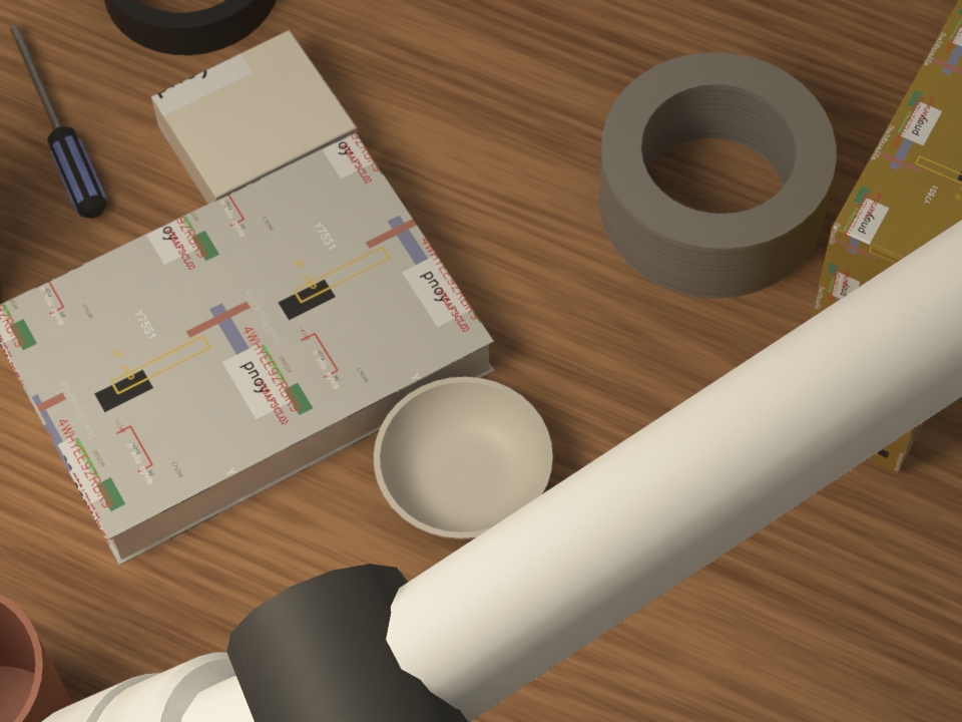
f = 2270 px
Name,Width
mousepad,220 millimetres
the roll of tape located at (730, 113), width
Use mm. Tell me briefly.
113 millimetres, roughly.
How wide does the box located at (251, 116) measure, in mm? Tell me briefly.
Around 84 millimetres across.
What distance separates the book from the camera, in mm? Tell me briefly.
About 1086 millimetres from the camera.
